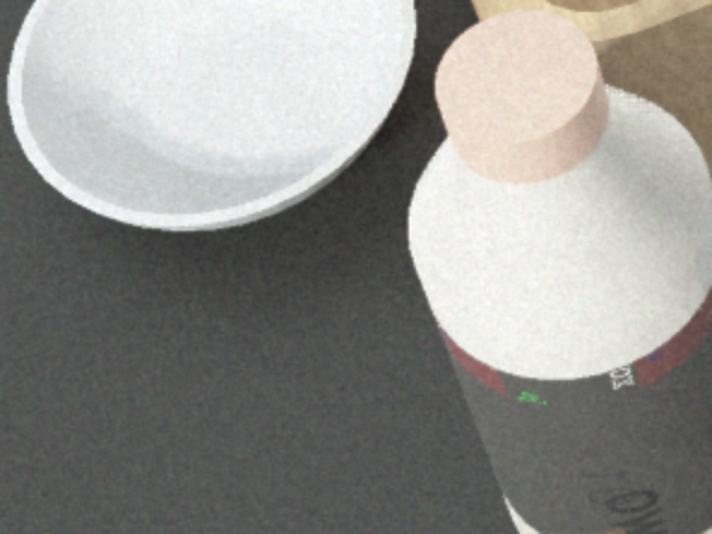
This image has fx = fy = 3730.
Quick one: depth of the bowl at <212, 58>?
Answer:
87.9 cm.
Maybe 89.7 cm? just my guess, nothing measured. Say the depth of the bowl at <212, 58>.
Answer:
87.9 cm.
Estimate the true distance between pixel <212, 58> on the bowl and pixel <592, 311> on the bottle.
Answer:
20.7 cm.
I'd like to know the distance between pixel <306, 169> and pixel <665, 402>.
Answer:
15.5 cm.
